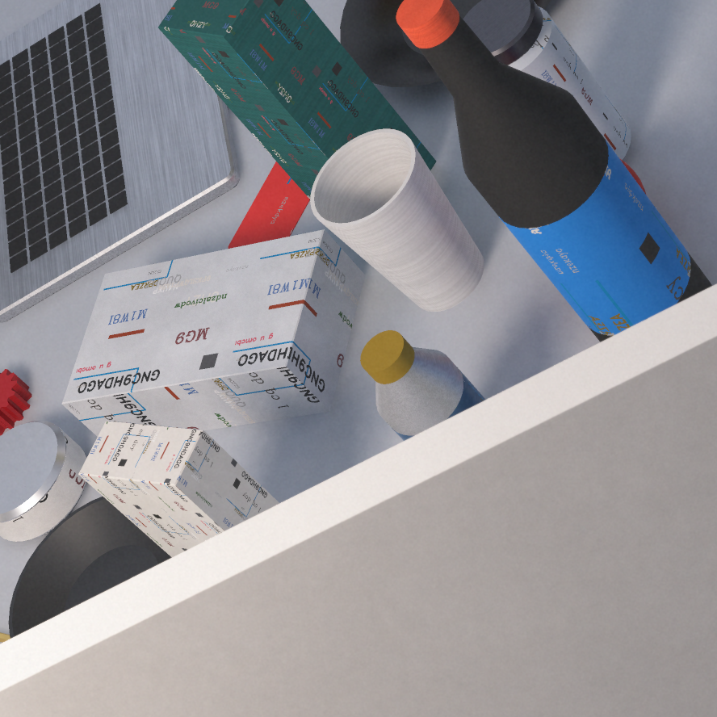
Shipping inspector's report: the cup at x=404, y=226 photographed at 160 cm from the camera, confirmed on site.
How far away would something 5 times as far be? 800 cm
